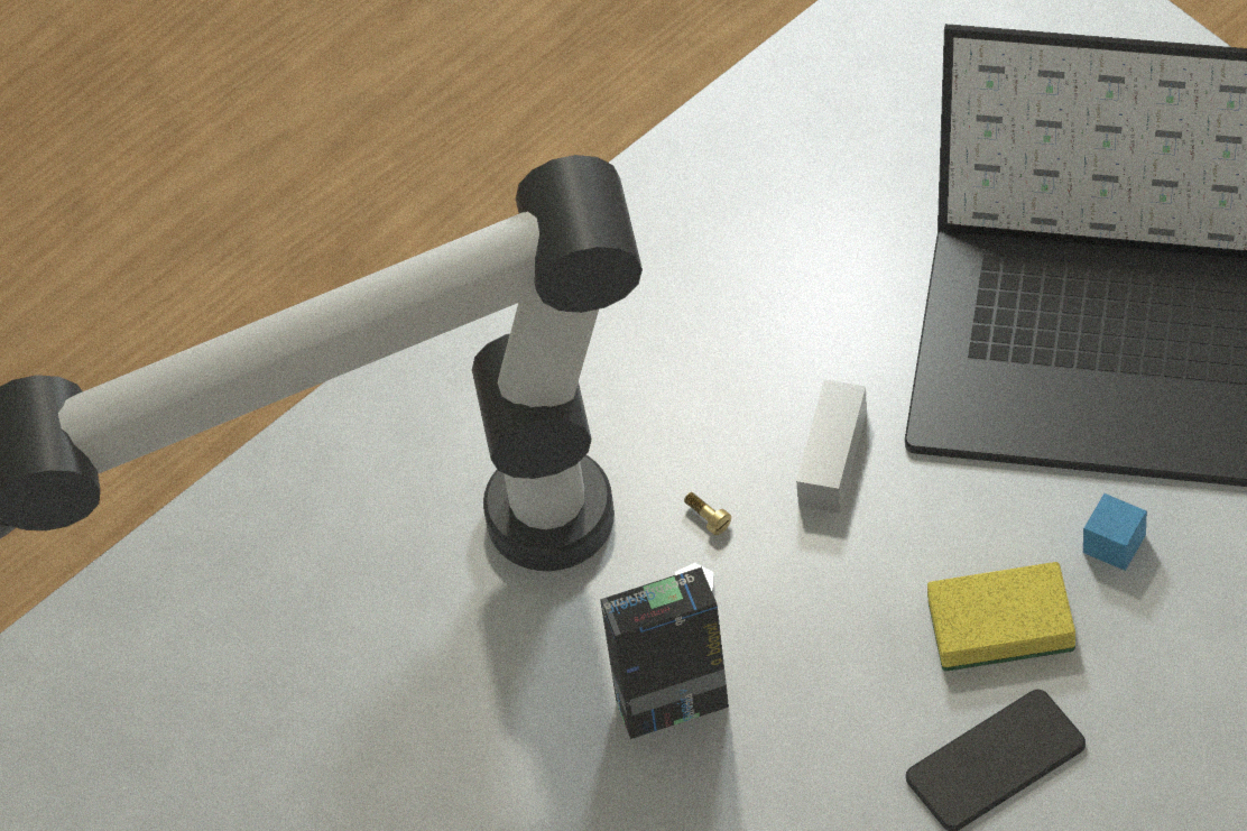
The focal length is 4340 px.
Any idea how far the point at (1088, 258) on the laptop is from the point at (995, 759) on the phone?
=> 0.51 m
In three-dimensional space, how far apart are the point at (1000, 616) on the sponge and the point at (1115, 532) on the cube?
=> 0.12 m or so.
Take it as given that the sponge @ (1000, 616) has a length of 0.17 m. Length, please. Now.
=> That's given as 0.17 m.
